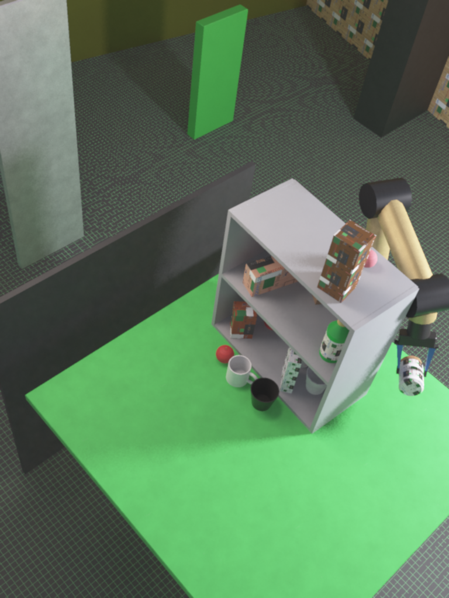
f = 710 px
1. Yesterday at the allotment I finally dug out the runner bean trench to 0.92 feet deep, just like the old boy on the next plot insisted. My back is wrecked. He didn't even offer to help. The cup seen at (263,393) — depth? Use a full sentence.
The distance from the camera to the cup seen at (263,393) is 7.4 feet.
